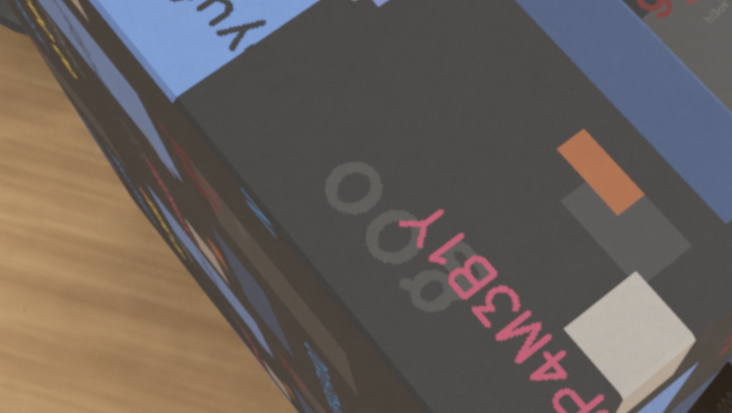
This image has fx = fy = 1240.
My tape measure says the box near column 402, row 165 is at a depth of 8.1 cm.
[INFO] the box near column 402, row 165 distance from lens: 8.1 cm.
